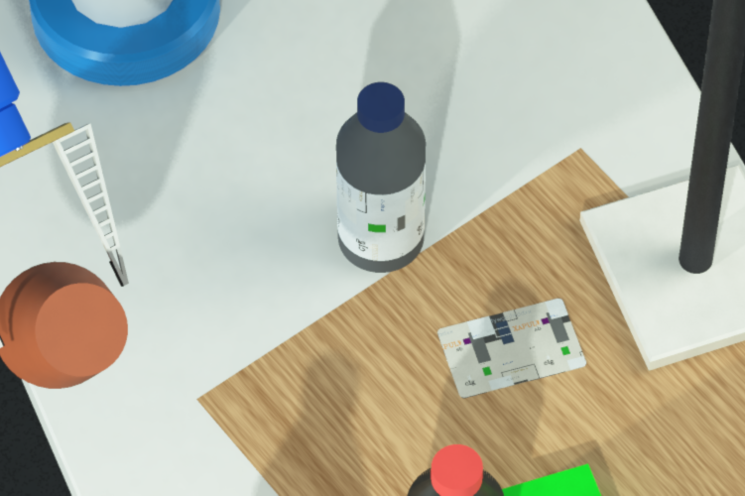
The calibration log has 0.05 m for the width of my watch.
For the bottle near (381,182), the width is 0.06 m.
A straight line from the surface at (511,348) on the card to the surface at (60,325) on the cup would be 0.39 m long.
